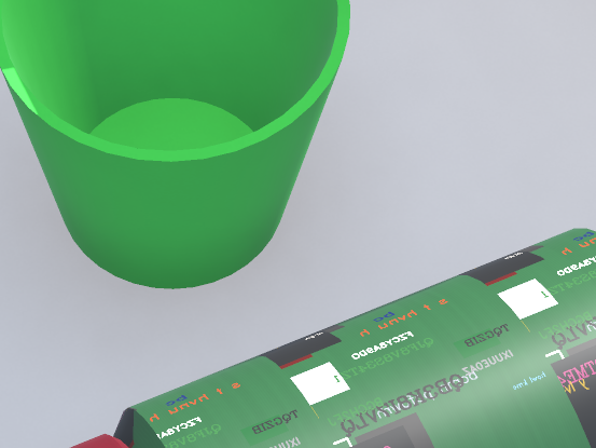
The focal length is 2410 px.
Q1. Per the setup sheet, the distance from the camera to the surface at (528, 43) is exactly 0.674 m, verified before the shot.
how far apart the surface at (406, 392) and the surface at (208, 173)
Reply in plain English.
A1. Straight-line distance, the surface at (406, 392) to the surface at (208, 173): 0.078 m.

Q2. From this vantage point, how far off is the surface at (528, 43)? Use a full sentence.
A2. The scene depth at the surface at (528, 43) is 0.674 m.

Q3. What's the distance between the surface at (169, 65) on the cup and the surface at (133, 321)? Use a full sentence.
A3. Measured point to point, the surface at (169, 65) on the cup and the surface at (133, 321) are 0.072 m apart.

